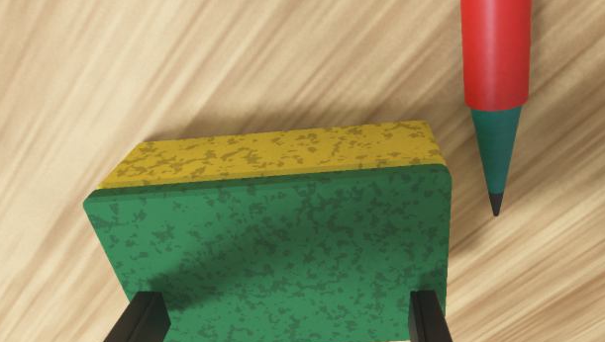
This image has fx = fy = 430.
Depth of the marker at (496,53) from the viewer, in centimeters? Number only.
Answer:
10
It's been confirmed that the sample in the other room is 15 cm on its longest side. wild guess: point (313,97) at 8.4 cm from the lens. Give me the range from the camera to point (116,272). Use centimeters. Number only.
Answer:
12
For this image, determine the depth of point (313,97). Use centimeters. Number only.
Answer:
12.7
